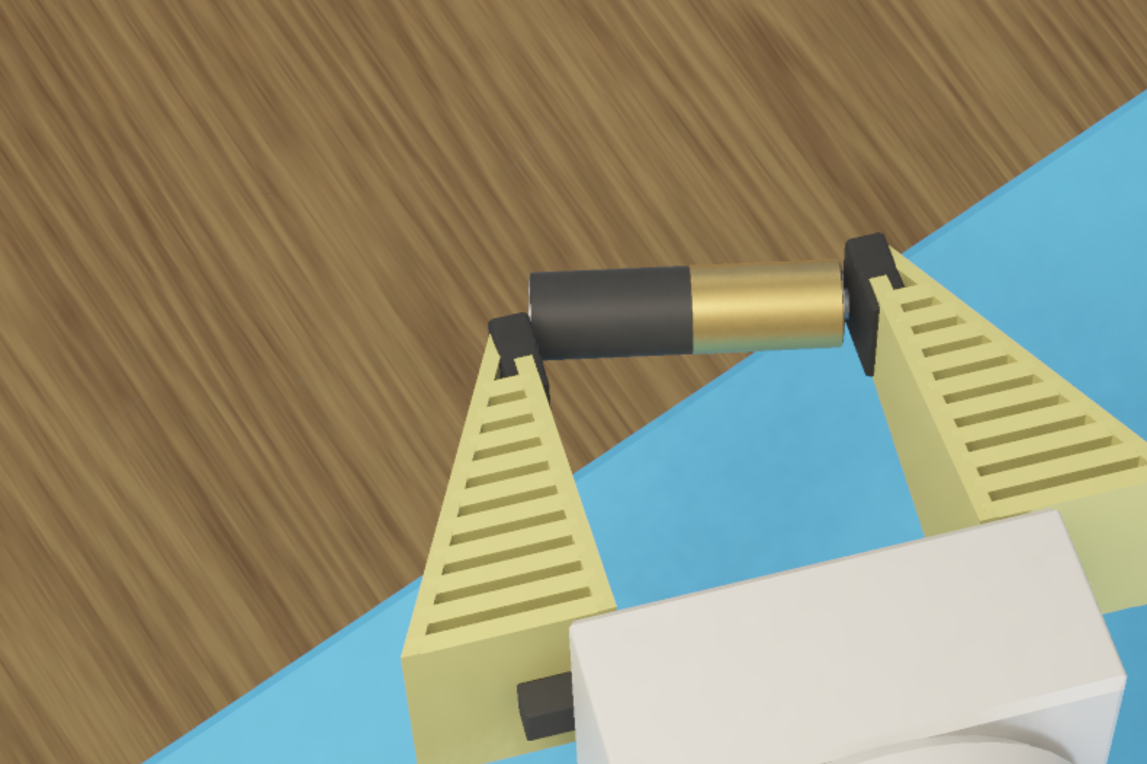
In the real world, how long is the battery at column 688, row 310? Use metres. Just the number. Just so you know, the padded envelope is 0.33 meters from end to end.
0.05
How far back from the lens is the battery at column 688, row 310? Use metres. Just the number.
0.49
